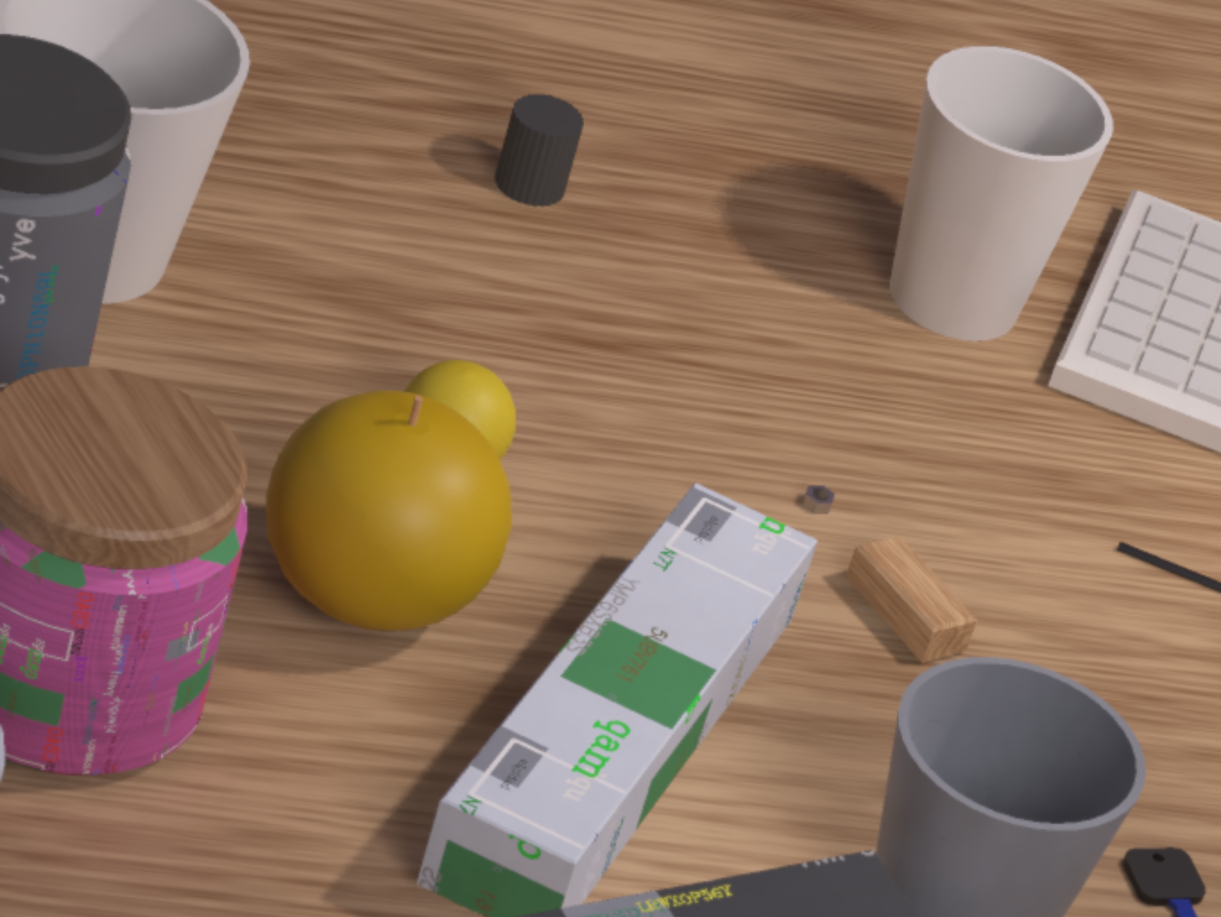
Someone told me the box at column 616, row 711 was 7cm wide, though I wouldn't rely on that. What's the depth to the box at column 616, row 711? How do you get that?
Physical span ≈ 5.3 cm
Opposite edges: (552, 663), (685, 763)
Span in the image = sqrt((685 - 552)^2 + (763 - 663)^2) = 166 px
Focal length ≈ 5230 px
Depth = focal length * physical span / span in the image = 5230 * 5.3 / 166 = 167.0 cm
